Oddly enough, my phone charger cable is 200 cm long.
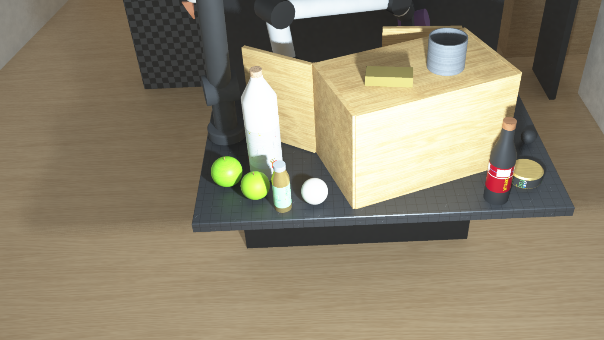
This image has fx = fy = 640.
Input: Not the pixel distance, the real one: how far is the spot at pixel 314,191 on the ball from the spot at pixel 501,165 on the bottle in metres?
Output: That's roughly 0.44 m.
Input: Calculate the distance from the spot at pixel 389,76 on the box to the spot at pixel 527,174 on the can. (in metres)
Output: Straight line: 0.44 m.
